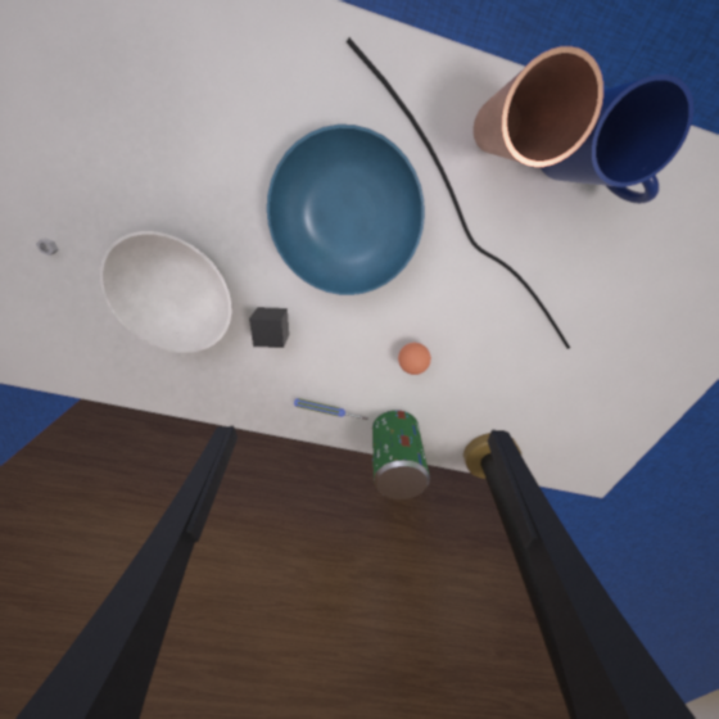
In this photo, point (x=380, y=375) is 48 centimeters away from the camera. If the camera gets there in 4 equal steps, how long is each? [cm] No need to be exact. 12 centimeters.
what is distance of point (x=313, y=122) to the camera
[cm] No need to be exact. 33 centimeters.
